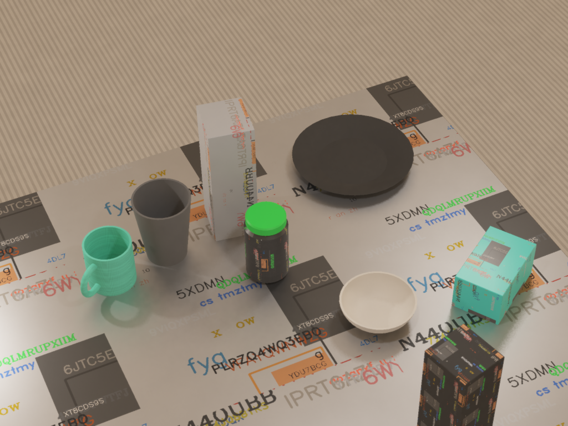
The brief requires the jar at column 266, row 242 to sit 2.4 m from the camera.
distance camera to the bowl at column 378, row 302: 1.81 m.
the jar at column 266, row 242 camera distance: 1.77 m.
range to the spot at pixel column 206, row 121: 1.78 m.
